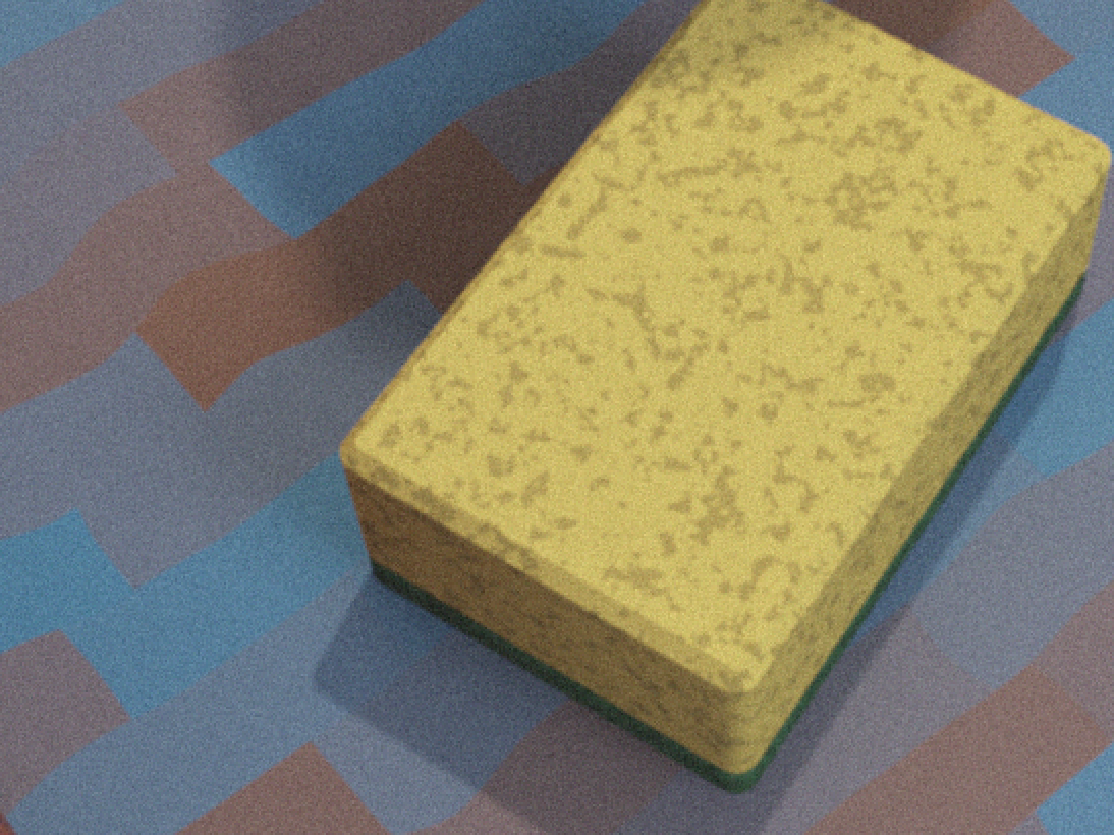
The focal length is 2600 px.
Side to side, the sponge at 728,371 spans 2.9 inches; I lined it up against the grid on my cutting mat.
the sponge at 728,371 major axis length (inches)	4.1
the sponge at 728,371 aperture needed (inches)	2.9
